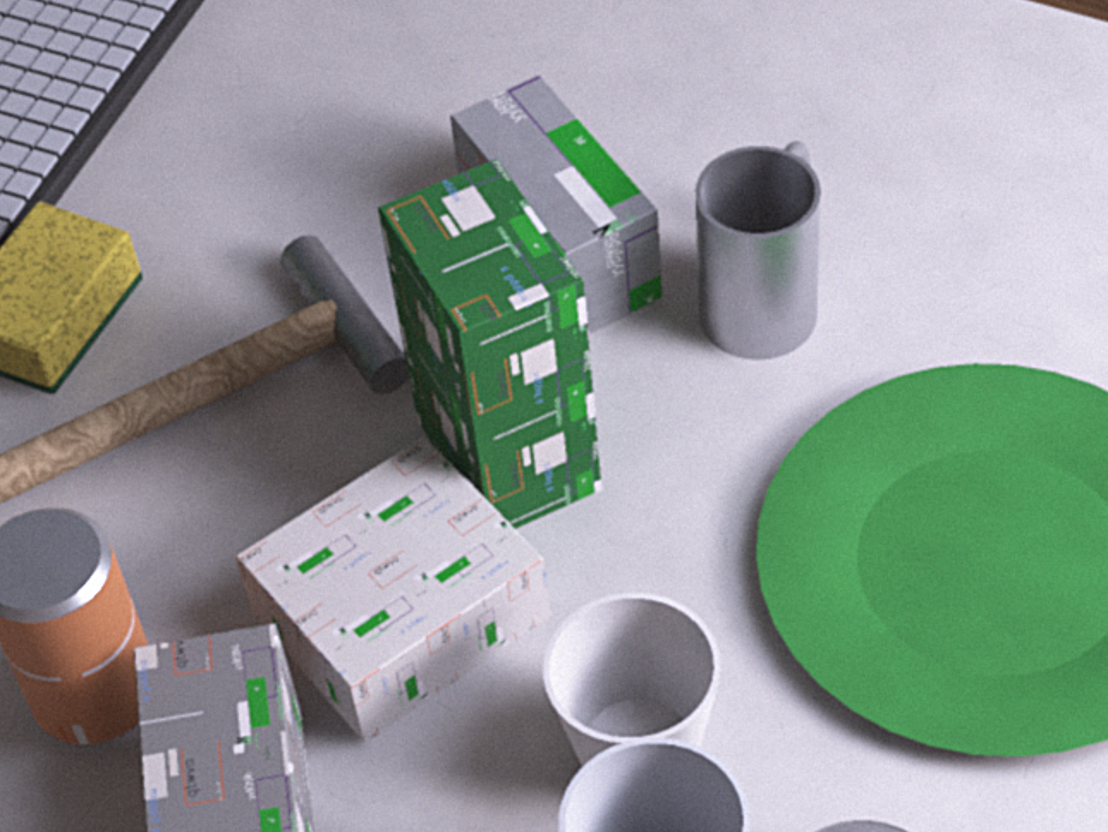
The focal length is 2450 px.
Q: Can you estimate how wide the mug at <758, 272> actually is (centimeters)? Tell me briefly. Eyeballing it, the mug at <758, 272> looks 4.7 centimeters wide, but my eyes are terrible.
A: Roughly 6.5 centimeters.
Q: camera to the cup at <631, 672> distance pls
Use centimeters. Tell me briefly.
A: Depth: 122.9 centimeters.
